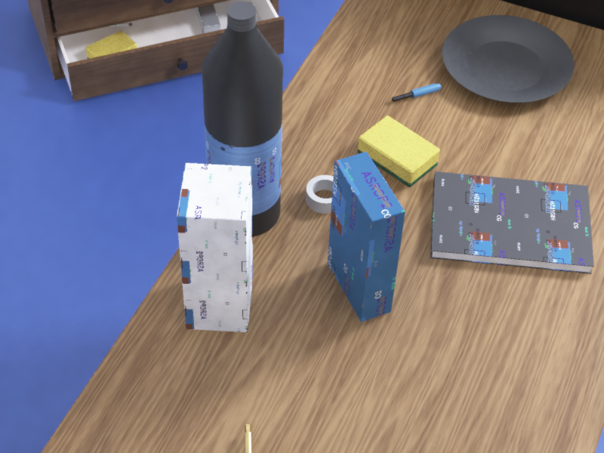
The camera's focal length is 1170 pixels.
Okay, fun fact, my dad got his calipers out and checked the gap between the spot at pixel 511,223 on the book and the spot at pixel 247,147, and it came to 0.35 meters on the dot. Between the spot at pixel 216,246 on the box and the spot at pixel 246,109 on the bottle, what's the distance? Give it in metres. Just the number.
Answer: 0.16
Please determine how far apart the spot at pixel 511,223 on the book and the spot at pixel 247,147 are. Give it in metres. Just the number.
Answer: 0.35
